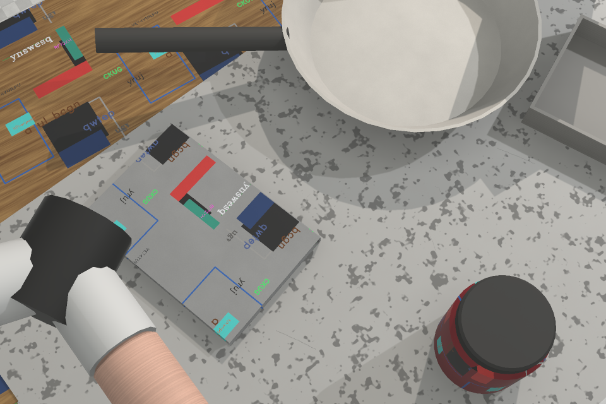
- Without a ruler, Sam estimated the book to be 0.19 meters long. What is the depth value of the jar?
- 0.55 meters.
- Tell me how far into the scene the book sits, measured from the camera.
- 0.67 meters.
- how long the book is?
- 0.17 meters.
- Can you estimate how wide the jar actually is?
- 0.08 meters.
